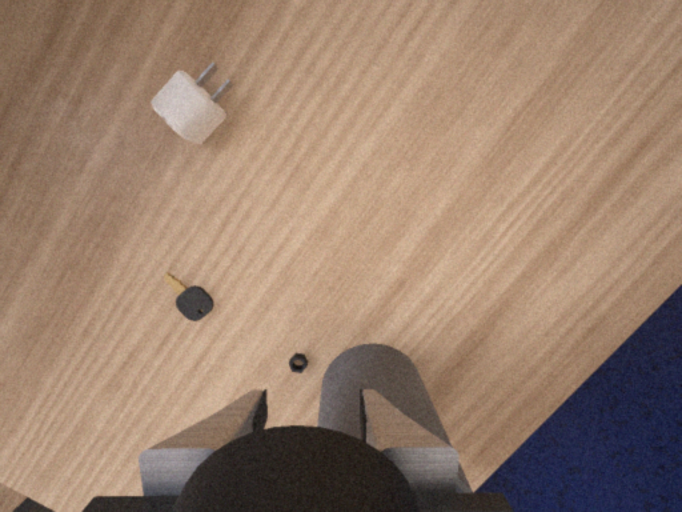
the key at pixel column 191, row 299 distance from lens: 0.213 m
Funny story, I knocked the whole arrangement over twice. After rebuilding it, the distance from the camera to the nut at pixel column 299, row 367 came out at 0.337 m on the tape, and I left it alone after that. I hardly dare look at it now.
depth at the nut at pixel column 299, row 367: 0.337 m
